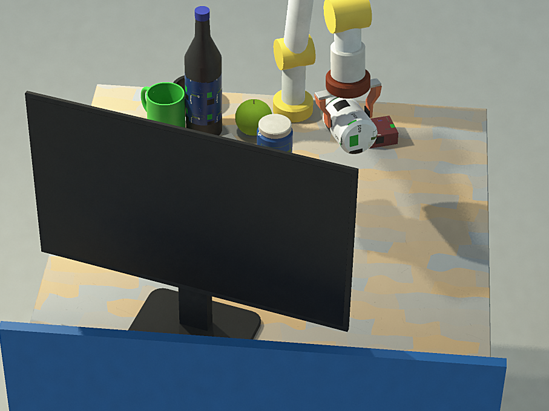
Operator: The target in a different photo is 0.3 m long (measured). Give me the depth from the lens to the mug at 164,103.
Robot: Somewhere near 3.48 m.
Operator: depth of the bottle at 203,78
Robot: Its depth is about 3.35 m.
